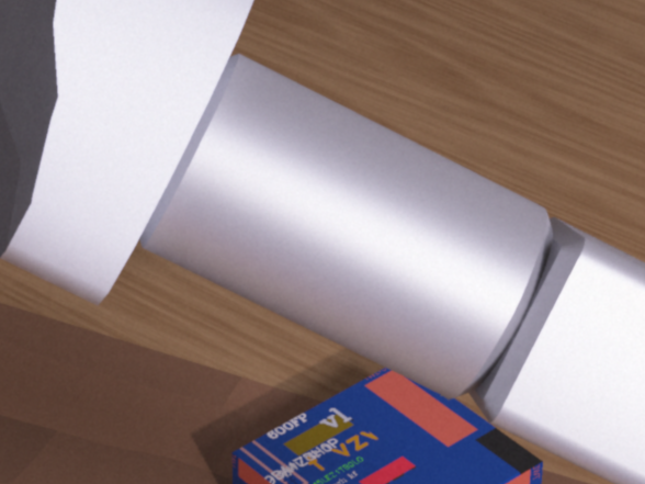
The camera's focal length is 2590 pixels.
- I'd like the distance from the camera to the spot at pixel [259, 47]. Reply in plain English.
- It's 46.1 inches away.
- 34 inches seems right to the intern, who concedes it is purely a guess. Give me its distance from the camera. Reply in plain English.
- Close to 46.1 inches.
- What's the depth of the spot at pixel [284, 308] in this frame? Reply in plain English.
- 21.2 inches.
